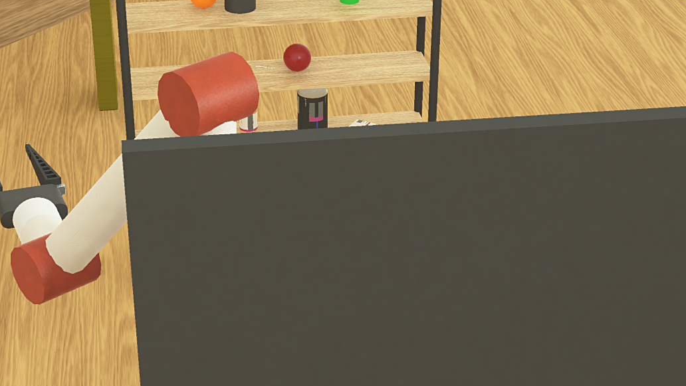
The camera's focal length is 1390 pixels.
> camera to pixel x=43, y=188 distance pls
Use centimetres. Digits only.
182.1
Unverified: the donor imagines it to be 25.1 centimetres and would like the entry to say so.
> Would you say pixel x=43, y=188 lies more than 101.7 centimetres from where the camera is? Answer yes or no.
yes
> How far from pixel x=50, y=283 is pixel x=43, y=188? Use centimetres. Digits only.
20.9
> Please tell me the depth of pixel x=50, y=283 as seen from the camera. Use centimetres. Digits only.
165.1
